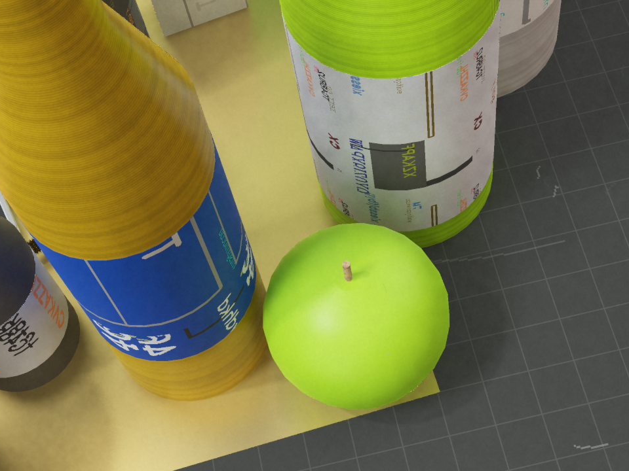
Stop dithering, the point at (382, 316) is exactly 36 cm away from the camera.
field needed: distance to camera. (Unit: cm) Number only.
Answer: 36
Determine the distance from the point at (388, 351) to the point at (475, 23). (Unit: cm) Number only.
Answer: 10.5
